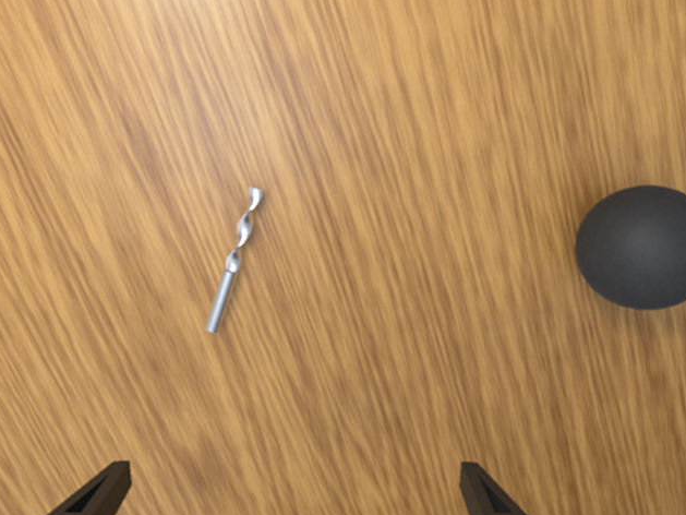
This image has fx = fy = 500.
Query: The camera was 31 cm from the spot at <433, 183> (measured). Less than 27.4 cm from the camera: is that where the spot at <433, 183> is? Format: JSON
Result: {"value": false}
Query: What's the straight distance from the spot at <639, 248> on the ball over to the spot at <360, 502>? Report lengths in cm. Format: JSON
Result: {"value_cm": 26}
